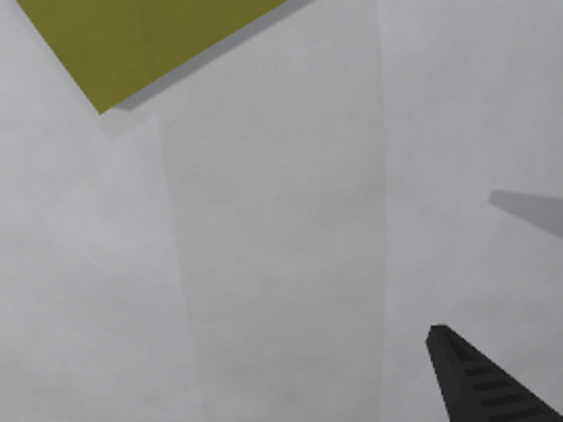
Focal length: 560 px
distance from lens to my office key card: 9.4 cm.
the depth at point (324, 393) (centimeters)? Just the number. 29.6
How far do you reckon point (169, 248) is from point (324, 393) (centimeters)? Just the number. 12.7
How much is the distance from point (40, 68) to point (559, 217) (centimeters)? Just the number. 23.8
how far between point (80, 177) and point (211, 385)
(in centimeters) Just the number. 13.6
